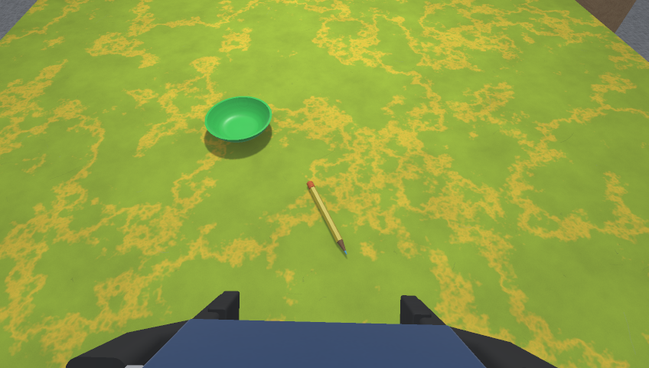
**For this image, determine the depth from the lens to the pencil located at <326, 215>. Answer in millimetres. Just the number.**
408

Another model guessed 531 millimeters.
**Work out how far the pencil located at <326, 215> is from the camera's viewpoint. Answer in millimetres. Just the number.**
408

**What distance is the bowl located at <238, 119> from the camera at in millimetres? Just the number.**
520

